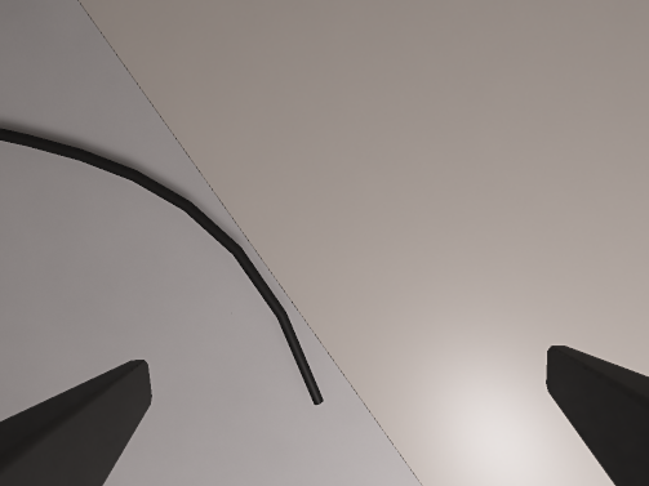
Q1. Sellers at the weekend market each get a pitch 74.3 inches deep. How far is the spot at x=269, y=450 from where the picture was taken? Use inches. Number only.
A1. 10.4

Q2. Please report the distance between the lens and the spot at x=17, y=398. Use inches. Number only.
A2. 10.1

